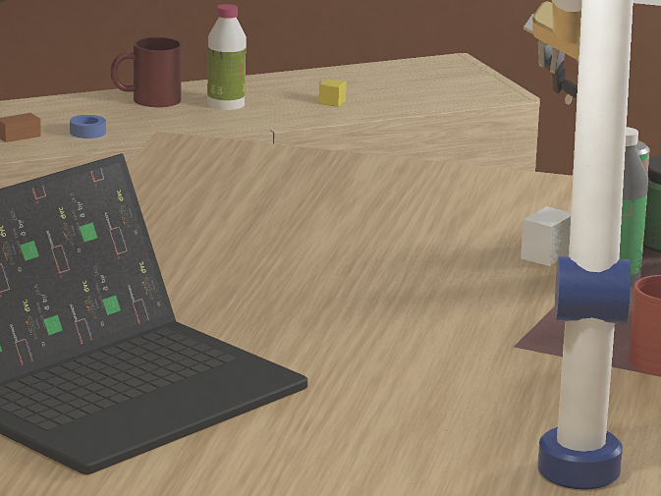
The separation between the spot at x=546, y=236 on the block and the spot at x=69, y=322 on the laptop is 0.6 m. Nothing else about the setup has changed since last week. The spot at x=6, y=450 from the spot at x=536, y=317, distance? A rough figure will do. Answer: 0.6 m
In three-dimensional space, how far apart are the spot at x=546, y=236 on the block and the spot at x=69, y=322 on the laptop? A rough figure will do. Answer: 0.6 m
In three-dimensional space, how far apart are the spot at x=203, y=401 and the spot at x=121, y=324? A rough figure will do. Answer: 0.2 m
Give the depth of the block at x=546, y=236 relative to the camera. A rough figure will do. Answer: 3.1 m
